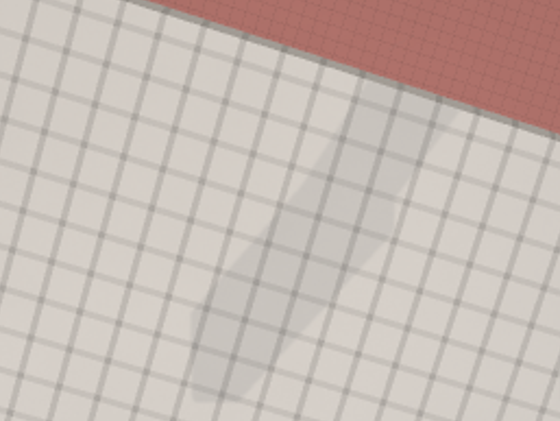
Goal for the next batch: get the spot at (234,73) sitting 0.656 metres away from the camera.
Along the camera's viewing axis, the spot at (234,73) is 0.135 metres out.
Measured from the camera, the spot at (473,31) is 0.88 metres away.
